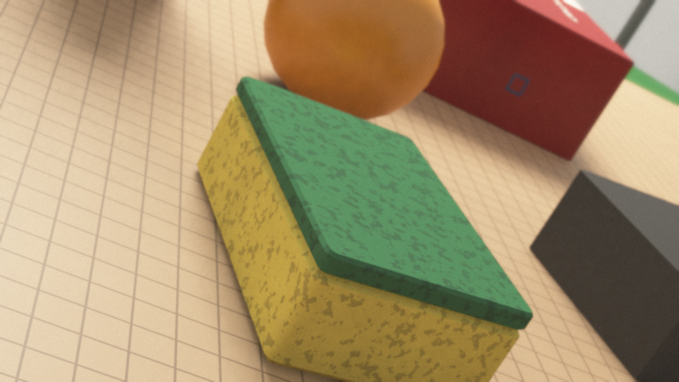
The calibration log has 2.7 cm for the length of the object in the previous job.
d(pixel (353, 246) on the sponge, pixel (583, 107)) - 34.9 cm
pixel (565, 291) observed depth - 43 cm
